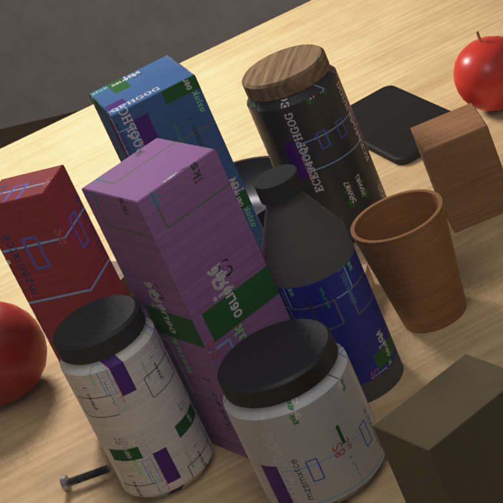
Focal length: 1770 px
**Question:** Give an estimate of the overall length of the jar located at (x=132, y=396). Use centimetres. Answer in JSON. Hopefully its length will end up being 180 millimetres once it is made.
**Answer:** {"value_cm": 13.8}

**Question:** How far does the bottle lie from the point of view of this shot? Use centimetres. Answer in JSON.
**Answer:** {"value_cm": 115.6}

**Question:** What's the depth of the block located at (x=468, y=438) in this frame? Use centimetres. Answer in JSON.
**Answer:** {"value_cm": 100.8}

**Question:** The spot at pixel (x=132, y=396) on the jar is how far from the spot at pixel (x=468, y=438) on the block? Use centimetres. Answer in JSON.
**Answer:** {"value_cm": 25.3}

